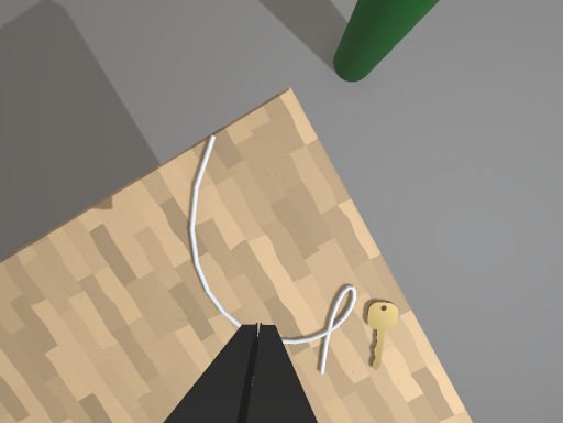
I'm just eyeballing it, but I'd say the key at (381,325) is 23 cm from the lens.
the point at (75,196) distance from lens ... 91 cm
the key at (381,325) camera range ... 25.4 cm
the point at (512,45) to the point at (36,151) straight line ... 114.9 cm
